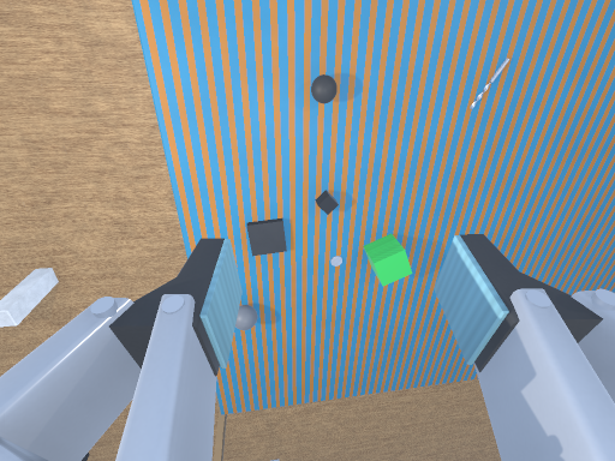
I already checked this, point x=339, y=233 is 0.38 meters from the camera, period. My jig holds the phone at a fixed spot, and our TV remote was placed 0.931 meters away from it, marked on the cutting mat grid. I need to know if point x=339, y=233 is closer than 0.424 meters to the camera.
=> yes
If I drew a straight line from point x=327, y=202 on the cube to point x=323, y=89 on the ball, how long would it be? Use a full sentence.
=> Measured point to point, point x=327, y=202 on the cube and point x=323, y=89 on the ball are 0.118 meters apart.
